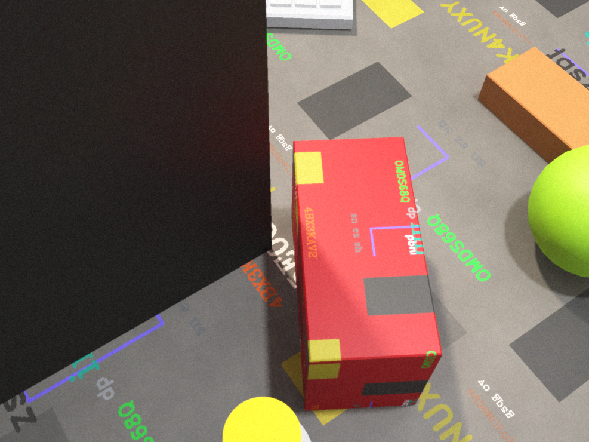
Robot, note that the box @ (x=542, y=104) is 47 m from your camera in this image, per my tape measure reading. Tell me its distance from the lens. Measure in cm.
47 m can't be right. It looks like about 47.3 cm.

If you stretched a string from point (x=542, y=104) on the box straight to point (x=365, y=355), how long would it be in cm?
approximately 24.6 cm

